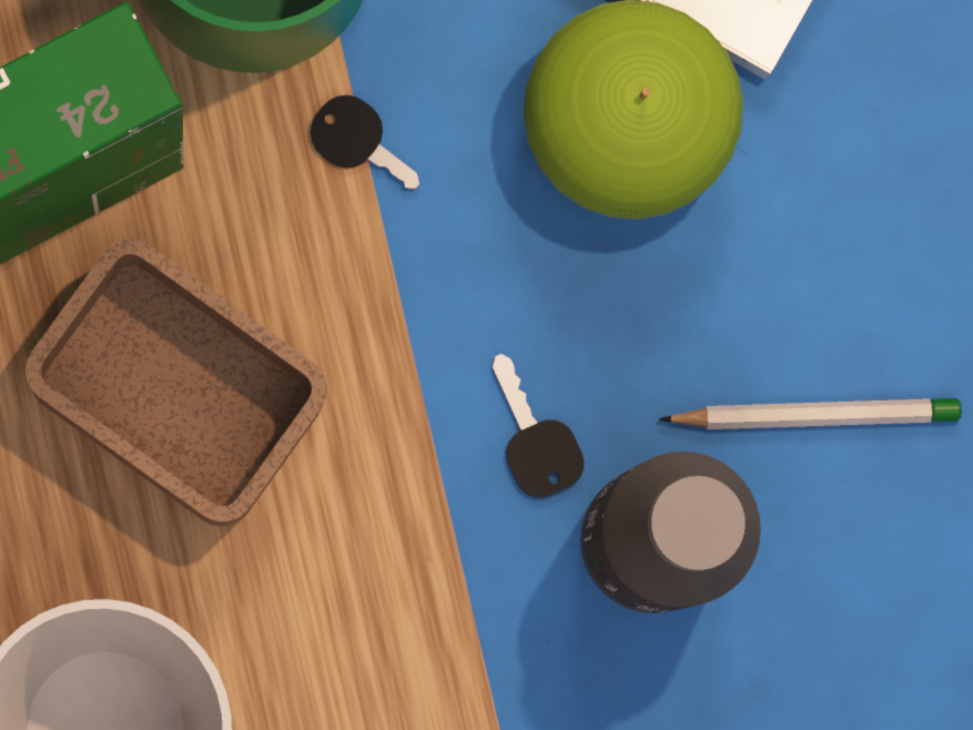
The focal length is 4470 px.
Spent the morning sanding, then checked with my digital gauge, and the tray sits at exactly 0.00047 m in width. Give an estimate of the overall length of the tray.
It comes to about 0.09 m.
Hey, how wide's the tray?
I think there's been a mix-up: it looks like 0.07 m, not 0.00047 m.
